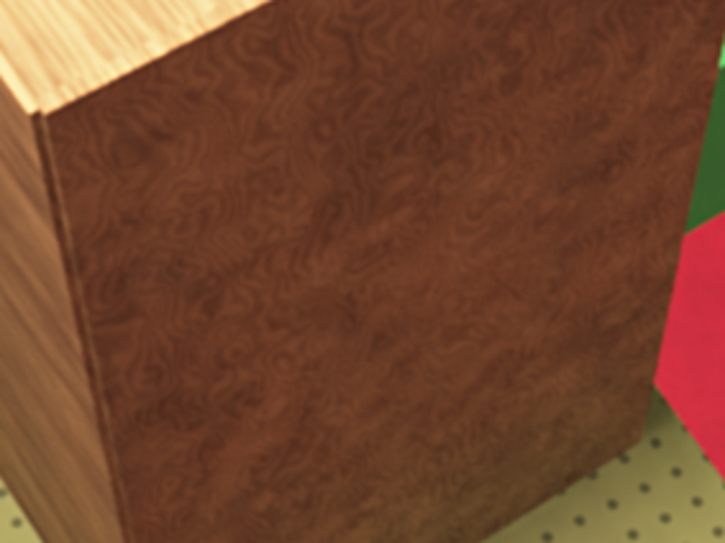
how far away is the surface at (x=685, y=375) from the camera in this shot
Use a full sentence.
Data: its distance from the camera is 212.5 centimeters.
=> The camera sees the surface at (x=685, y=375) at a depth of 212.5 centimeters.
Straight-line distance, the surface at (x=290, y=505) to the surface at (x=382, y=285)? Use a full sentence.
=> As the crow flies, the surface at (x=290, y=505) to the surface at (x=382, y=285) is 15.1 centimeters.
